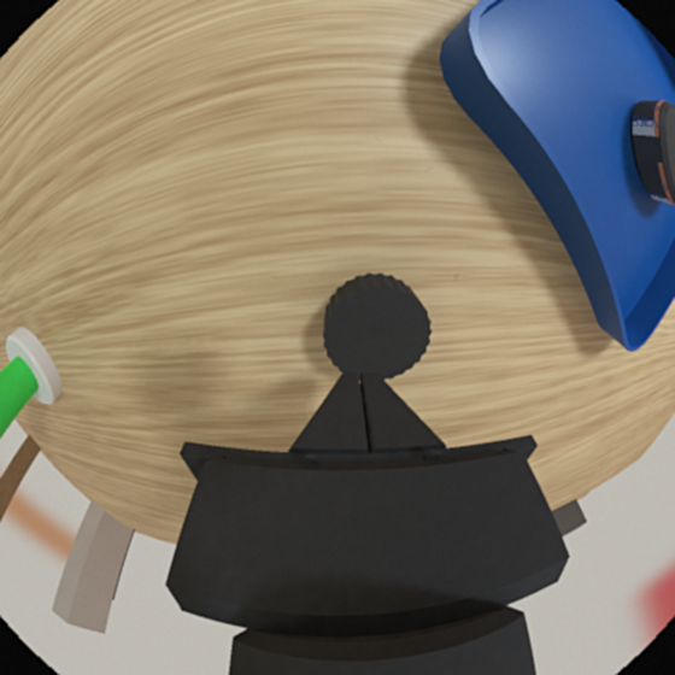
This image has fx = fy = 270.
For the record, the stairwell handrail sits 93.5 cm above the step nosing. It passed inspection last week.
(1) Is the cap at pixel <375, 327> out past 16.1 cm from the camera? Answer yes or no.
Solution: No.
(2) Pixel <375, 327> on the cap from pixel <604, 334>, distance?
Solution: 22.4 cm.
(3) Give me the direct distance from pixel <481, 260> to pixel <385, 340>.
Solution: 7.2 cm.
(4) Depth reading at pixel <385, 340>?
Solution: 13.3 cm.
